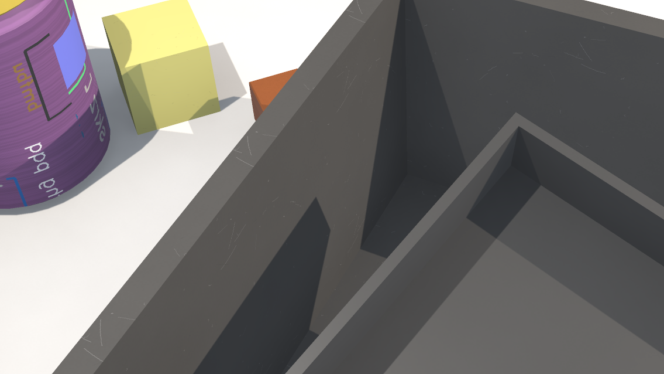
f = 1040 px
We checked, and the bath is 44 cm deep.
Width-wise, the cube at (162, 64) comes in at 5 cm.
